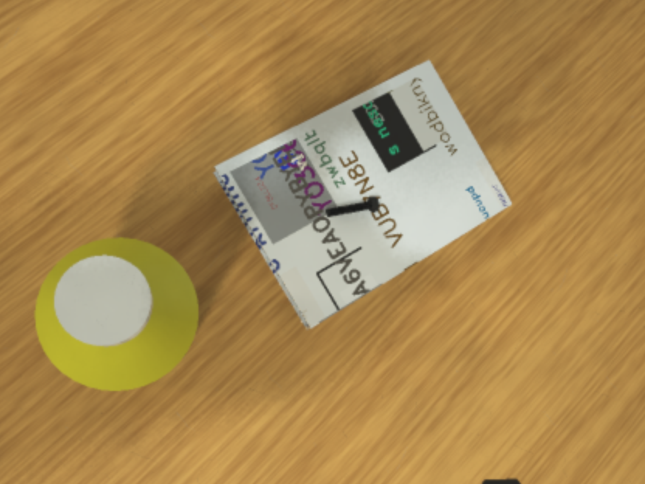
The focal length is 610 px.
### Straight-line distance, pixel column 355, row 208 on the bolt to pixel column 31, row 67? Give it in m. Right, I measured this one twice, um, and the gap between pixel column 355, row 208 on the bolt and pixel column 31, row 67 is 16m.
Roughly 0.223m. The 16m figure must have the wrong number or unit.

